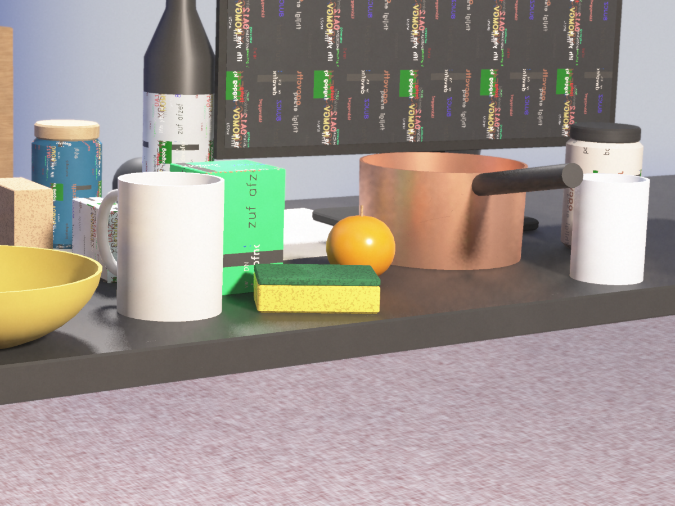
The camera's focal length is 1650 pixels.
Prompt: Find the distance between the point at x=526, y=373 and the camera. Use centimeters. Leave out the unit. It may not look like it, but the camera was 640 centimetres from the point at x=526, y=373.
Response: 640

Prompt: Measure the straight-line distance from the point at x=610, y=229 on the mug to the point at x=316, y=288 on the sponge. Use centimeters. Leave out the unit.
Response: 41

